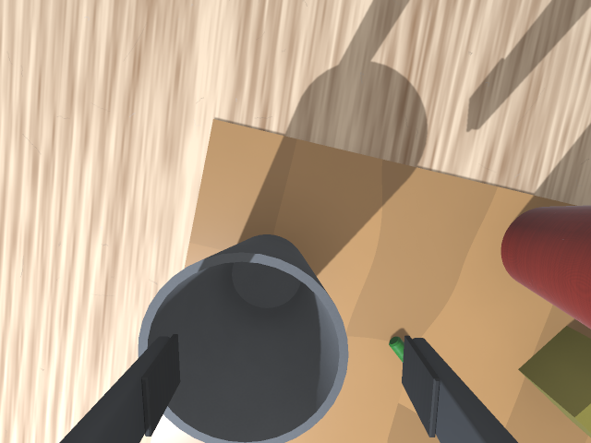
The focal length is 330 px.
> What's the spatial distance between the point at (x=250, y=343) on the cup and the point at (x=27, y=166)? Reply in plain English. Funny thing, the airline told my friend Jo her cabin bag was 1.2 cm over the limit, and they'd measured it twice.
A straight line from the point at (x=250, y=343) on the cup to the point at (x=27, y=166) would be 16.8 cm long.
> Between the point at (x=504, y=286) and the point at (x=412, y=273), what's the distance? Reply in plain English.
From the point at (x=504, y=286) to the point at (x=412, y=273) it is 5.8 cm.
